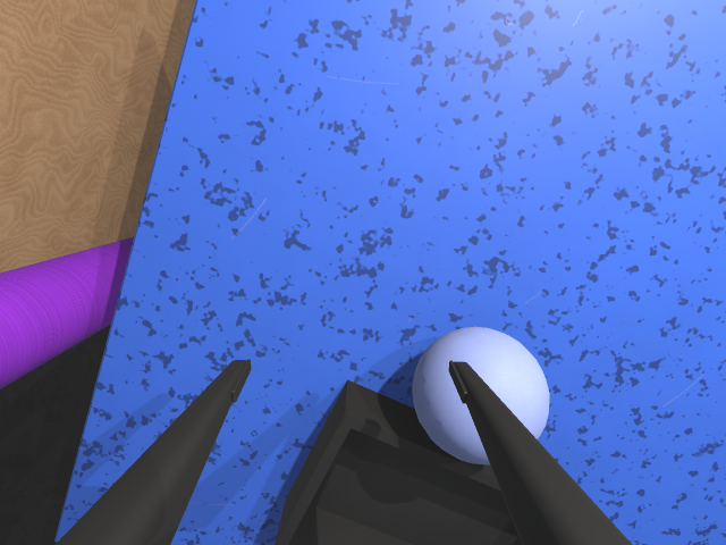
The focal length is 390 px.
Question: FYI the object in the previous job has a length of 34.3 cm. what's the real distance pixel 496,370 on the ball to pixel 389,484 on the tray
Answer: Approx. 12.8 cm.

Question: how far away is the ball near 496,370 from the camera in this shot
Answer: Approx. 17.2 cm.

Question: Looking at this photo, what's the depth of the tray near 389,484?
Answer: Approx. 25.1 cm.

